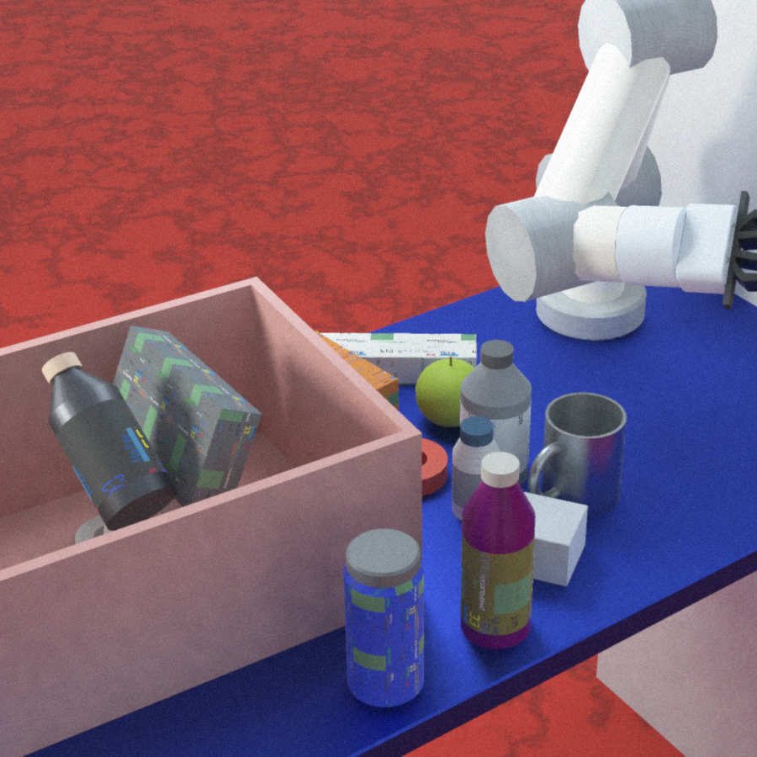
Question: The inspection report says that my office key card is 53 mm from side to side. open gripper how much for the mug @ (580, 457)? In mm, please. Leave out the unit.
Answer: 76

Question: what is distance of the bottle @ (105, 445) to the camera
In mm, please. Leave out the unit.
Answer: 1239

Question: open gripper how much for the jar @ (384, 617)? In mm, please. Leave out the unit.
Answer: 60

